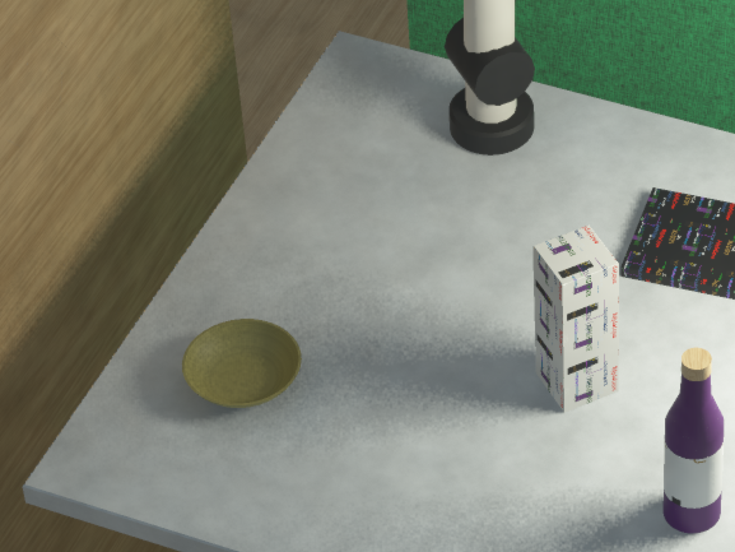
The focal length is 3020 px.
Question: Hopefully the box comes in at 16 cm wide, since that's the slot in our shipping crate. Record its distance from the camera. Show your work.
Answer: Physical size ≈ 8.9 cm
Endpoints: (535, 320), (618, 318)
Size in the image = sqrt((618 - 535)^2 + (320 - 318)^2) = 83 px
Depth = focal length * physical size / size in the image = 3020 * 8.9 / 83 = 323.8 cm
